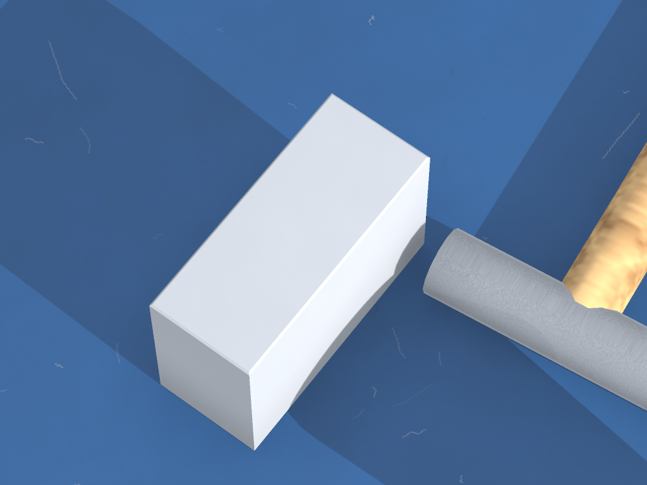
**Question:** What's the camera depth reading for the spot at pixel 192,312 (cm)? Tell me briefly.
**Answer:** Around 92.1 centimeters.

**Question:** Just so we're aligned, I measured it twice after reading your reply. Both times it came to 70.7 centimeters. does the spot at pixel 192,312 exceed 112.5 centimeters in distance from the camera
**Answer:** No

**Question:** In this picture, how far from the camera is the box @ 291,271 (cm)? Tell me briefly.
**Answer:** The depth is 71.2 centimeters.

